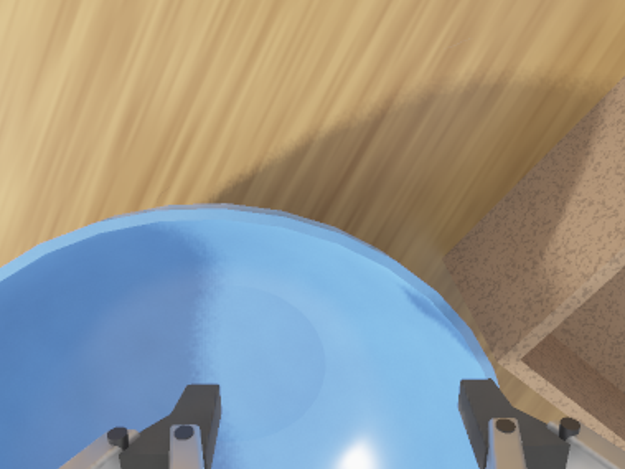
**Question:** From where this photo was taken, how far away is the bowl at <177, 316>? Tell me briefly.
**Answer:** Maybe 240 mm.

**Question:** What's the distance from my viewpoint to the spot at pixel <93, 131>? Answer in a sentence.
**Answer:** I'd estimate 214 mm.

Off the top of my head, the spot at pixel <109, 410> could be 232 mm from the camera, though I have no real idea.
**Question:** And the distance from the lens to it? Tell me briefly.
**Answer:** Close to 252 mm.

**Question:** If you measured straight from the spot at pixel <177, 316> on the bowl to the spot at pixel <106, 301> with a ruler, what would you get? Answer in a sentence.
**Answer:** I'd say 27 mm.

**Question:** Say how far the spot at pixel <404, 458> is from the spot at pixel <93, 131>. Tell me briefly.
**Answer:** About 168 mm, straight-line.

